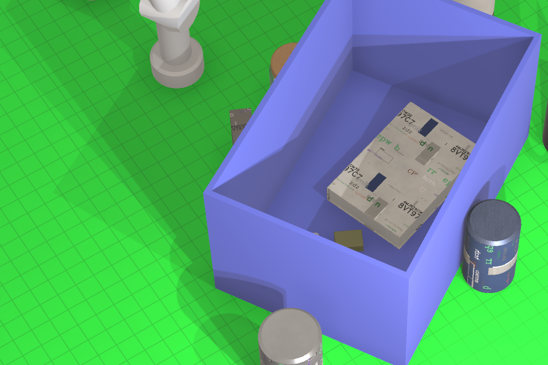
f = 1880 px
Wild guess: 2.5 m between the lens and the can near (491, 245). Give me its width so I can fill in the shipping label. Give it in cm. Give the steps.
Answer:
Distance ≈ 225.8 cm
Edges: (464, 242), (517, 249)
Span in the image = √((517 - 464)² + (249 - 242)²) = 53 px
Physical span = distance · span in the image / focal length = 225.8 · 53 / 1880 = 6.4 cm
